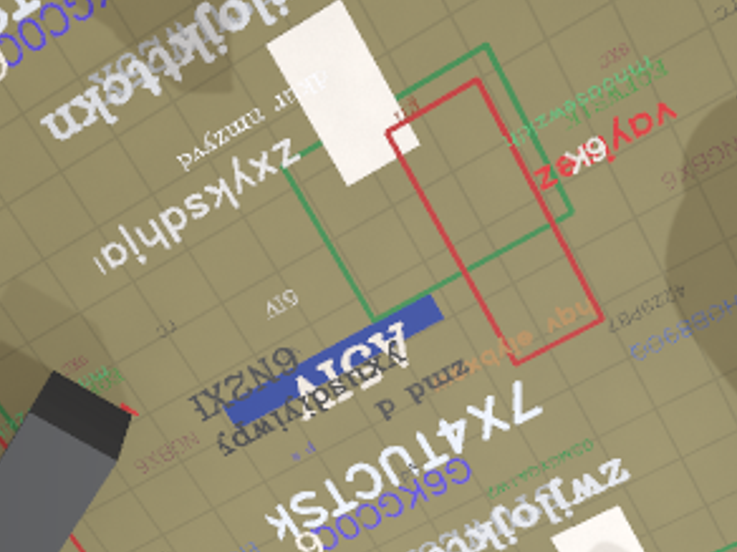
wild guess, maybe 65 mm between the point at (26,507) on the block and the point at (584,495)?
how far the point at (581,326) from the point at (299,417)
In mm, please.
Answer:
83
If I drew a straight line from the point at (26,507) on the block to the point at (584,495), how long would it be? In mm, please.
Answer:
160
